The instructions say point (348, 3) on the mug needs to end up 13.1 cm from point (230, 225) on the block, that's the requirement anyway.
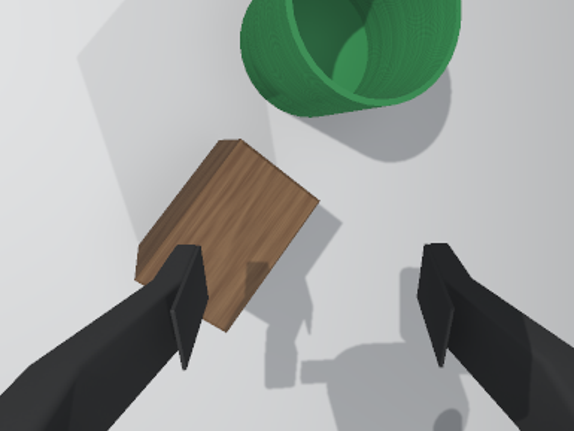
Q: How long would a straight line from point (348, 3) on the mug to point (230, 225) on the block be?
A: about 17.1 cm
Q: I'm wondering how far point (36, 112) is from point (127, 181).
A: about 5.7 cm
